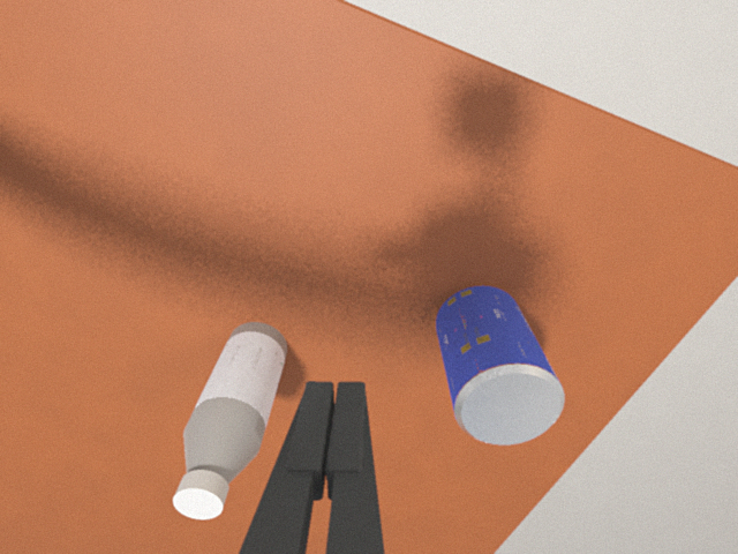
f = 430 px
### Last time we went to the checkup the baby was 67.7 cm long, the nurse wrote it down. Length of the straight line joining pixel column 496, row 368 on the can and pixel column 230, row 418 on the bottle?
18.2 cm

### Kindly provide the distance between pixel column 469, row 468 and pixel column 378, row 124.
38.2 cm

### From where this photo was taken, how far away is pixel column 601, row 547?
214.5 cm

